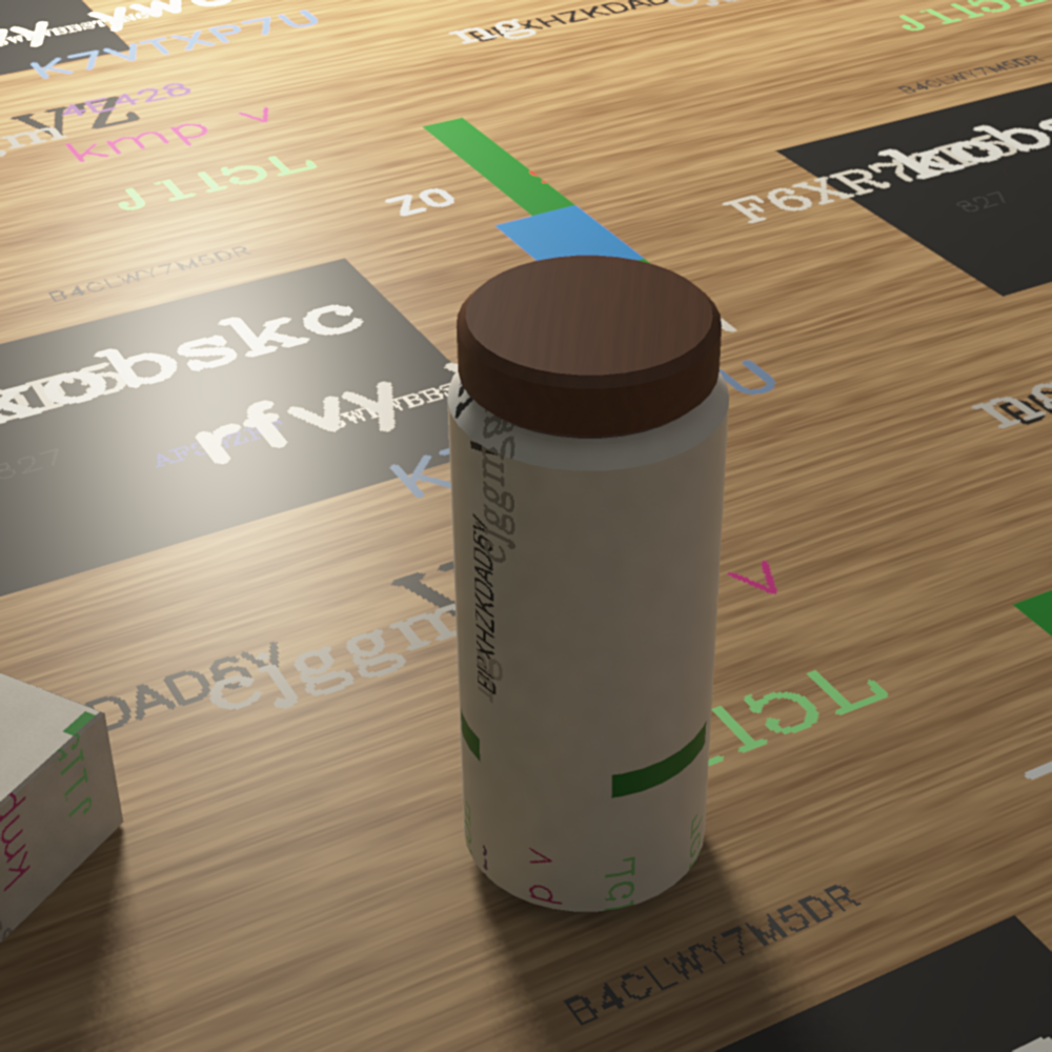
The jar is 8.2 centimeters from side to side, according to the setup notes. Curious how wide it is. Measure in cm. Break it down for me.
True size ≈ 8.2 cm (from the question)
Answer: 8.2 cm
